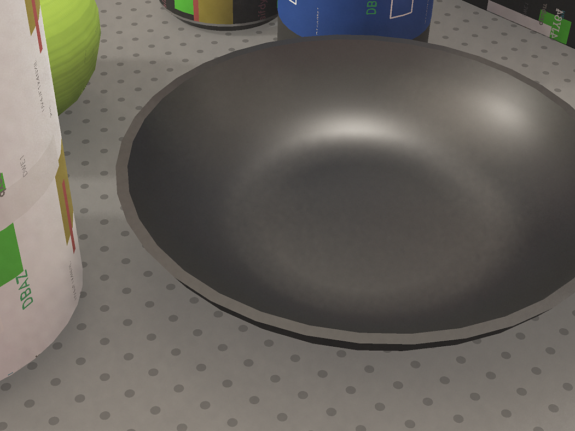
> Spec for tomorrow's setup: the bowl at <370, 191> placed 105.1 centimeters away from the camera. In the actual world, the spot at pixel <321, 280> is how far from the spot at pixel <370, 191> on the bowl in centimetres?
4 cm
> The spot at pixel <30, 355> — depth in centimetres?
21.6 cm
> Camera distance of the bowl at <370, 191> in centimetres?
27.2 cm
